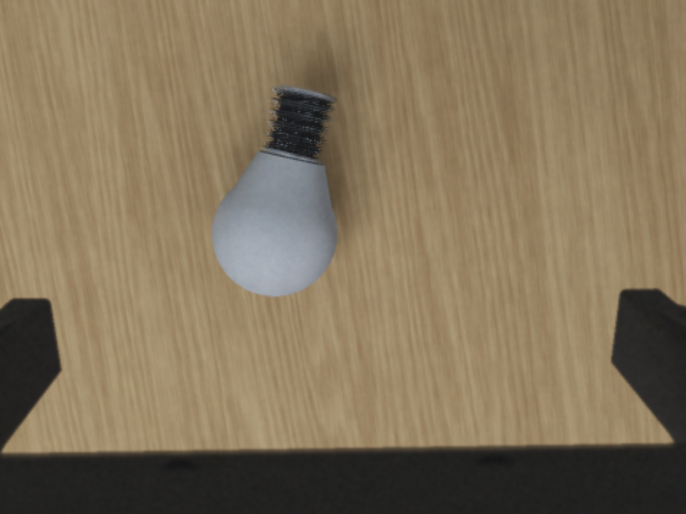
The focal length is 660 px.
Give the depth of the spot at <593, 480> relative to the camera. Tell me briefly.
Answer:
It's 6.7 cm away.
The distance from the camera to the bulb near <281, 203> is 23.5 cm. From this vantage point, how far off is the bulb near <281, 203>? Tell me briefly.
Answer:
You said it's 23.5 cm.
